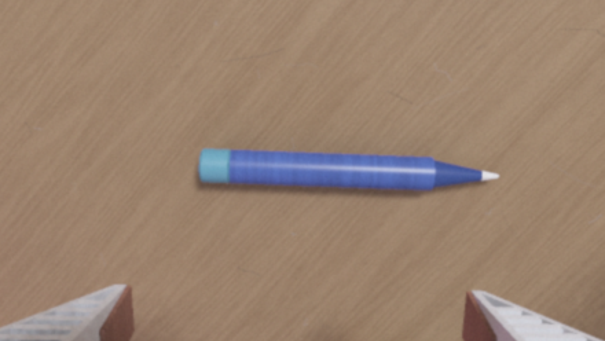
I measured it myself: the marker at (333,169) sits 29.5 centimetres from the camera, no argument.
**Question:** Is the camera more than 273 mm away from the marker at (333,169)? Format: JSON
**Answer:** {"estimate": true}

